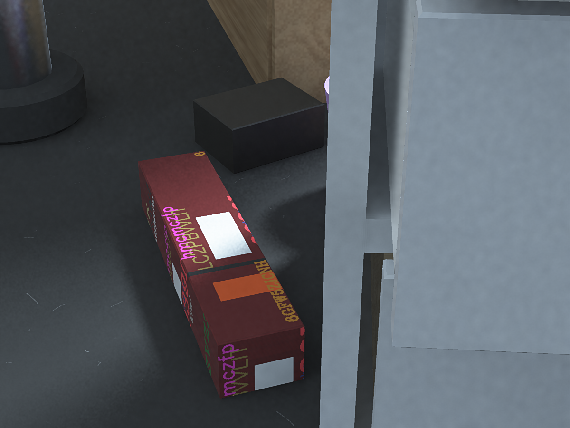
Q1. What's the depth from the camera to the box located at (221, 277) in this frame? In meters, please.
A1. The box located at (221, 277) sits 0.474 m from the camera.

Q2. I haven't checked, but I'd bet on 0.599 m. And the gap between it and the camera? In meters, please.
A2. The box located at (221, 277) is at a depth of 0.474 m.

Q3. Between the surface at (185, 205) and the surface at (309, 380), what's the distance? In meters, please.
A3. Between the surface at (185, 205) and the surface at (309, 380), the distance is 0.135 m.

